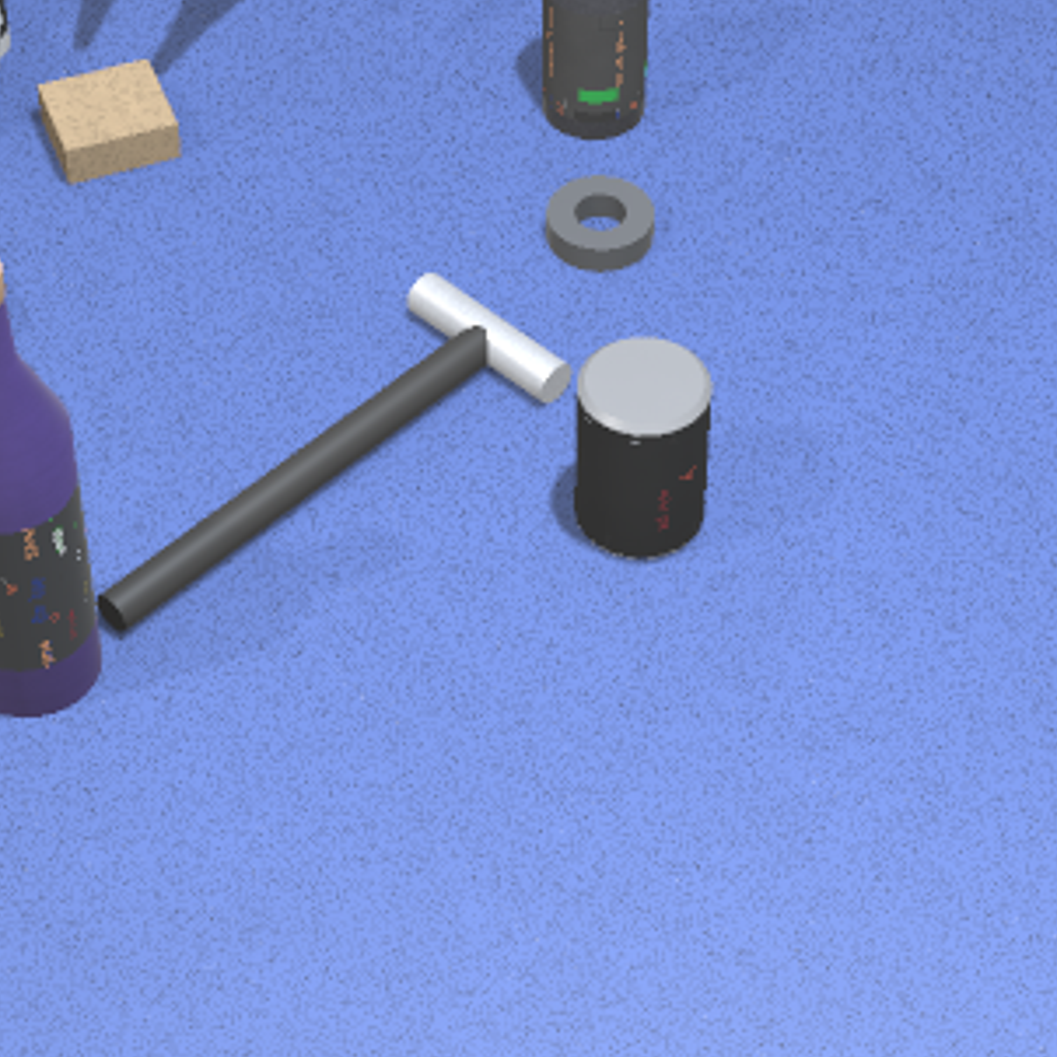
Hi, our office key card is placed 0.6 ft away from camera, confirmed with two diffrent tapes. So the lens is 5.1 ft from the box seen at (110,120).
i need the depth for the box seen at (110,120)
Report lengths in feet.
That's 5.1 ft.
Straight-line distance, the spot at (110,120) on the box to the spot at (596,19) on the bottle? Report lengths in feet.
Straight line: 0.7 ft.
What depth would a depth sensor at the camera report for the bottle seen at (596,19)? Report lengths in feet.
5 ft.
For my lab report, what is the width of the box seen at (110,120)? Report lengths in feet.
0.2 ft
